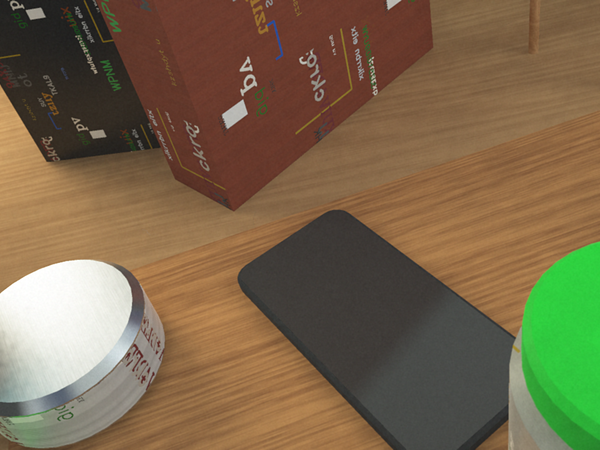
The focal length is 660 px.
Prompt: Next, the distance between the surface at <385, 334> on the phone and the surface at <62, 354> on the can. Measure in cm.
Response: 14

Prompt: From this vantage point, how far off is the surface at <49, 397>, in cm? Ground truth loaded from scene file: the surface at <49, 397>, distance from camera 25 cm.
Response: 25

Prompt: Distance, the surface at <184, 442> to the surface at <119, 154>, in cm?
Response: 21

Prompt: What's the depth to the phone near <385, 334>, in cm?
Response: 27

